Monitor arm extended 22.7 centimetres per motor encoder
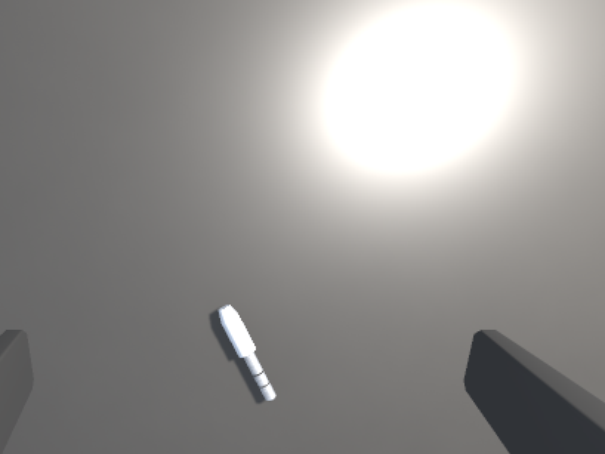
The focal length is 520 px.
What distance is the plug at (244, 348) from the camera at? 27.2 centimetres
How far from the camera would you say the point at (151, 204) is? 26.6 centimetres
